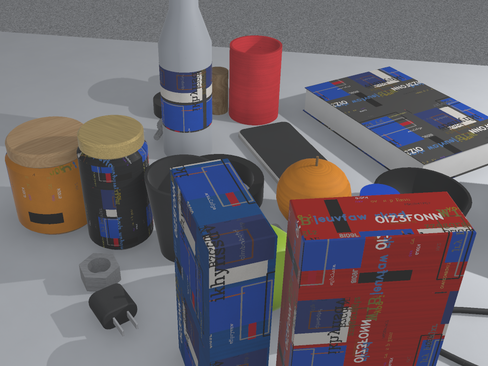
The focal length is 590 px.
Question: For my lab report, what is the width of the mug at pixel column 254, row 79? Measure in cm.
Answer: 7 cm

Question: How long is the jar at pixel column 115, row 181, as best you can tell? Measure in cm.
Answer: 13 cm

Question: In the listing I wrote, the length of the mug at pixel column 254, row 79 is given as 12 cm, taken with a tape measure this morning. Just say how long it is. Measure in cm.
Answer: 12 cm

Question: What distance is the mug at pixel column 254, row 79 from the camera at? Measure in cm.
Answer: 75 cm

